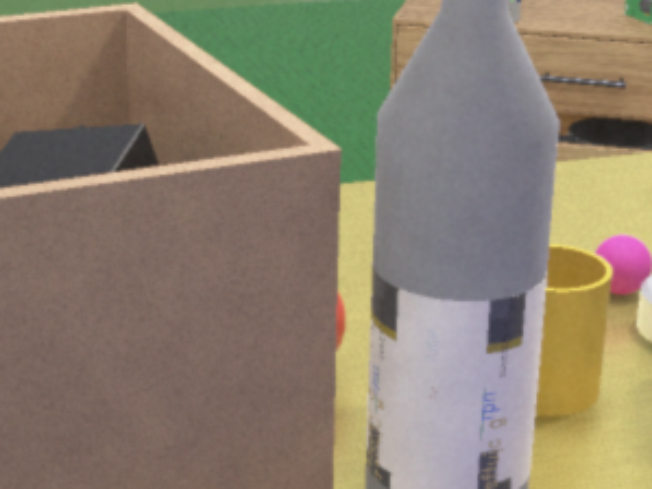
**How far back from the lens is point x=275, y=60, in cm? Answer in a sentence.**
Point x=275, y=60 is at a depth of 502.7 cm.

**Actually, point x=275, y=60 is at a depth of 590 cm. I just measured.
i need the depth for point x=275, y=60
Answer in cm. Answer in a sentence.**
Point x=275, y=60 sits 590 cm from the camera.

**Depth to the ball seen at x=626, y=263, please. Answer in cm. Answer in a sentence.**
Measured from the camera, the ball seen at x=626, y=263 is 131.9 cm away.

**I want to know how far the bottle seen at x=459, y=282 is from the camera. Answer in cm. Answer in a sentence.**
Seen from the camera, the bottle seen at x=459, y=282 lies at a depth of 89.3 cm.

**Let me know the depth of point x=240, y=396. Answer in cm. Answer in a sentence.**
Point x=240, y=396 is at a depth of 93.3 cm.

